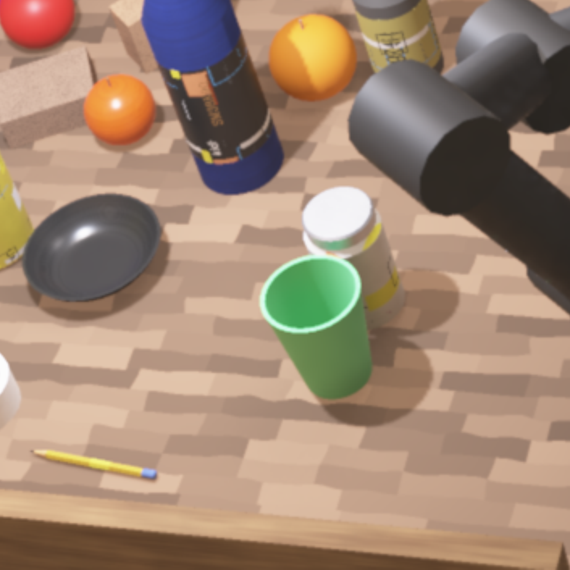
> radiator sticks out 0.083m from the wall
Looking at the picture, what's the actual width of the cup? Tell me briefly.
The true width of the cup is 0.07m.
